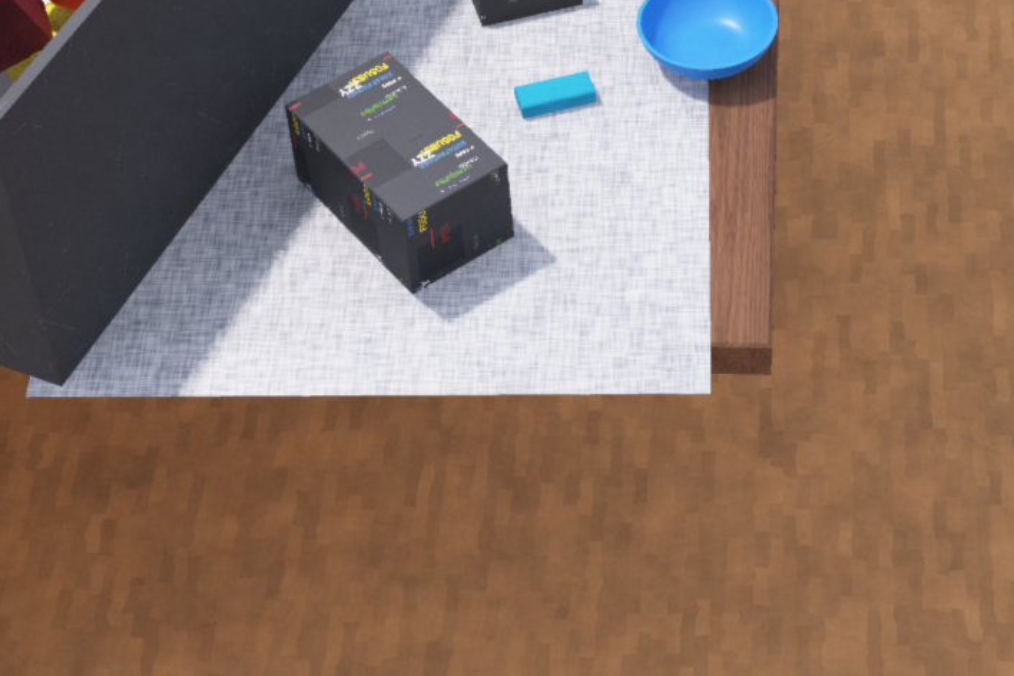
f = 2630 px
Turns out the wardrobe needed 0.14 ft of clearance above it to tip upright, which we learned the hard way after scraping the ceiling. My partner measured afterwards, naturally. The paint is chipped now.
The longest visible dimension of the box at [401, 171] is 0.5 ft.
